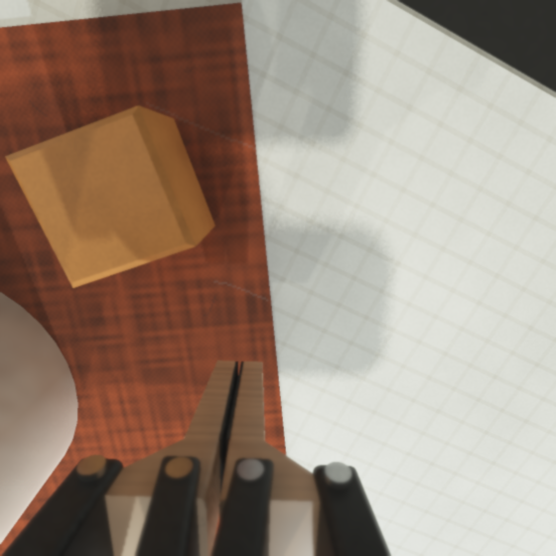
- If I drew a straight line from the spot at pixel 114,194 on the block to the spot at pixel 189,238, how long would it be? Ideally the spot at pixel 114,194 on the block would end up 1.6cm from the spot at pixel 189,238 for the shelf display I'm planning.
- 1.8cm
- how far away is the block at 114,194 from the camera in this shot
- 8.6cm
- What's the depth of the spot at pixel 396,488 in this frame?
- 15cm
